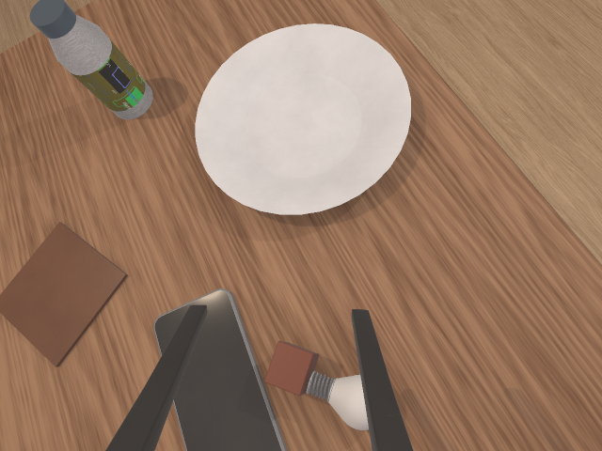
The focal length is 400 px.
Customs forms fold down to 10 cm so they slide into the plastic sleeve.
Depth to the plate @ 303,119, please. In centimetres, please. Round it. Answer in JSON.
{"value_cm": 37}
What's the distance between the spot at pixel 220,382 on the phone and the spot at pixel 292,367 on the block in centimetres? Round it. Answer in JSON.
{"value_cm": 7}
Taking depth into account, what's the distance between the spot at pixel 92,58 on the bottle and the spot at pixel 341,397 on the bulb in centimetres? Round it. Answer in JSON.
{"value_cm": 33}
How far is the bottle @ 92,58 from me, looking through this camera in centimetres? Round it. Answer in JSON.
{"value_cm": 34}
